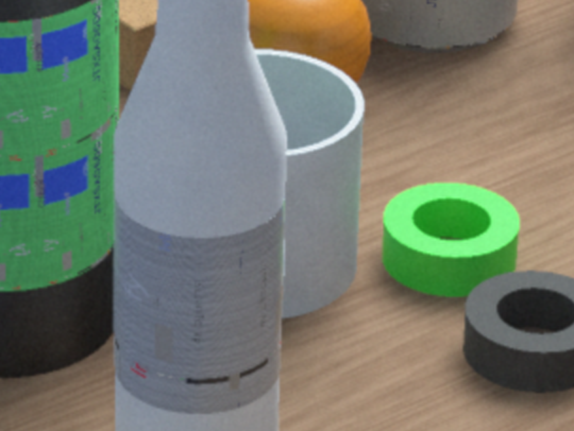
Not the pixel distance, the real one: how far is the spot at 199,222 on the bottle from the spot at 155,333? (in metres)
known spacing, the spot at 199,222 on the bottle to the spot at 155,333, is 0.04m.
I get 0.04m.

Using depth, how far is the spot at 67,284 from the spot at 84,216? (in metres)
It comes to 0.02m.

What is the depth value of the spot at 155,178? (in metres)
That's 0.95m.

